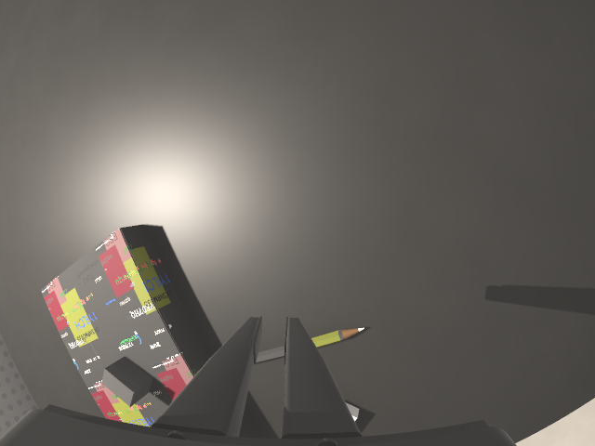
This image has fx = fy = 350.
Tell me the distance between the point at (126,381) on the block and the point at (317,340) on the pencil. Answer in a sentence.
I get 17.6 cm.
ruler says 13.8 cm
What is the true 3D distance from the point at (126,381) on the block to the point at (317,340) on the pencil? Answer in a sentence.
No need to estimate: it's 13.8 cm.
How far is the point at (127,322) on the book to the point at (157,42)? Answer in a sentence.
I get 21.3 cm.
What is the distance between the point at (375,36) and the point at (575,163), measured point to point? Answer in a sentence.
I get 15 cm.
